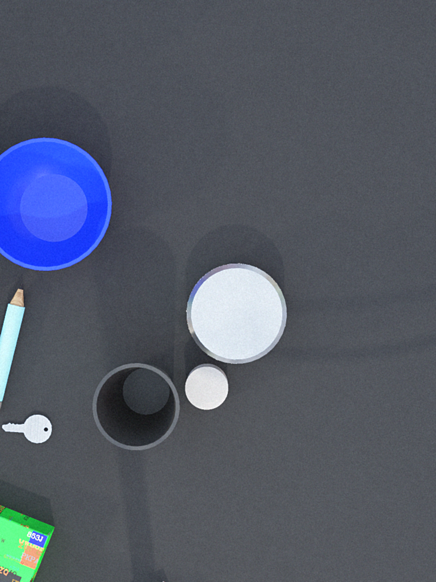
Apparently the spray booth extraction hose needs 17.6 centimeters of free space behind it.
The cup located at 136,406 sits 77.2 centimeters from the camera.
